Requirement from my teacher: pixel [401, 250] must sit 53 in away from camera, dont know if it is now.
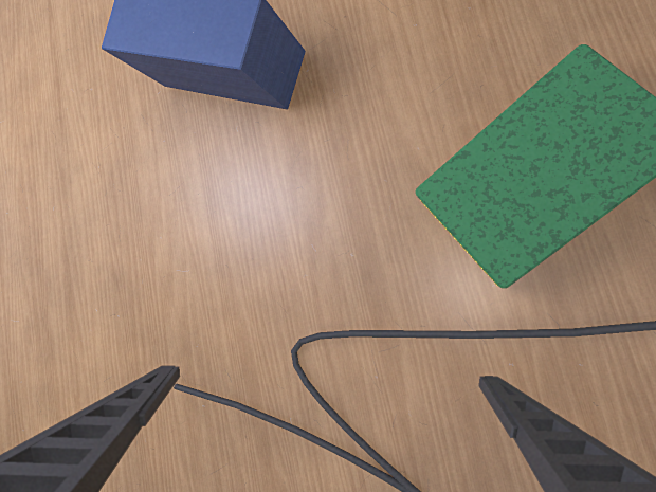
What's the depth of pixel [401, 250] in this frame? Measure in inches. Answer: 8.2
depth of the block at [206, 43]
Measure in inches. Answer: 8
